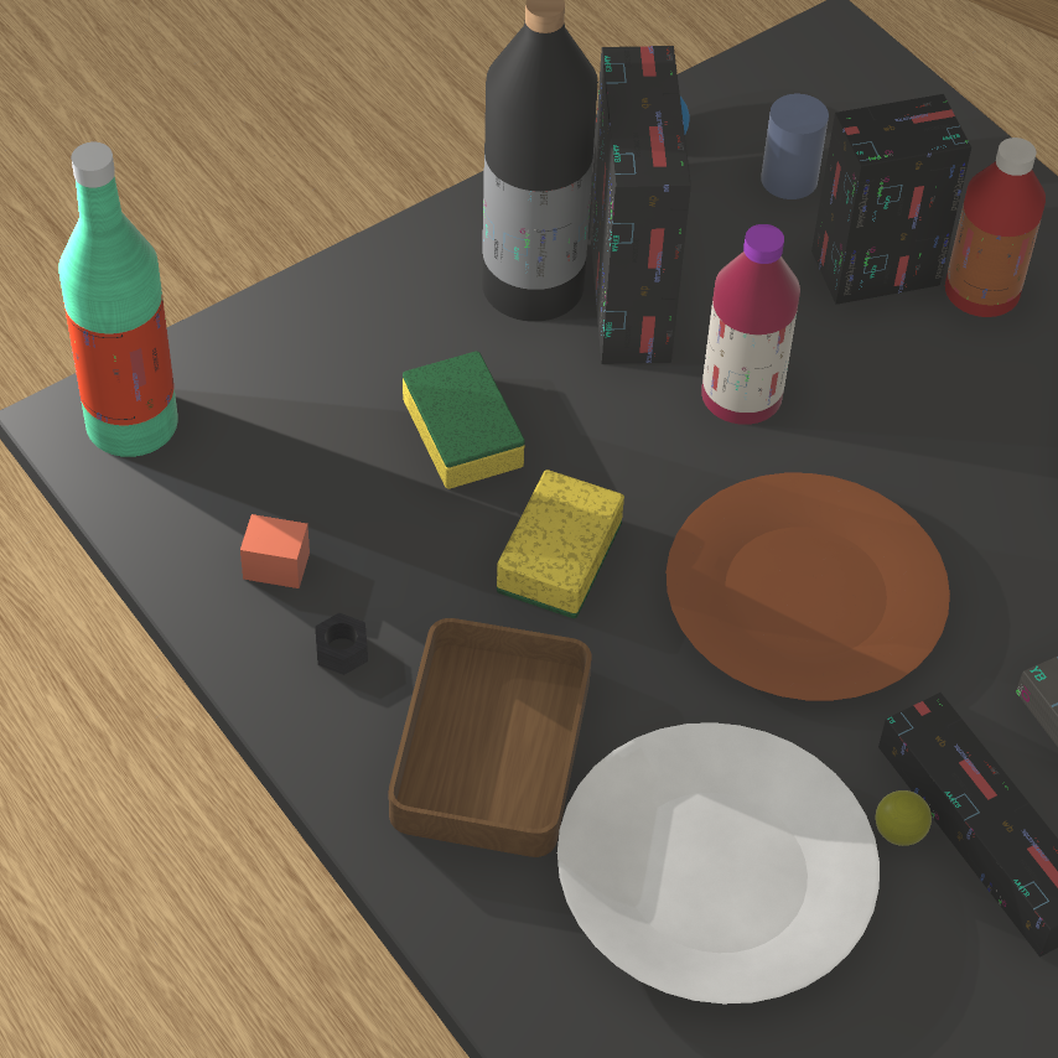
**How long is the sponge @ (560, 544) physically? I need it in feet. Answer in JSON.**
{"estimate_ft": 0.4}

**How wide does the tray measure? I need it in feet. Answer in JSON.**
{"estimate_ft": 0.4}

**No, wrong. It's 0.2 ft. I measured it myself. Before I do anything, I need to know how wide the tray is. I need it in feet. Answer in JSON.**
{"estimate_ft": 0.2}

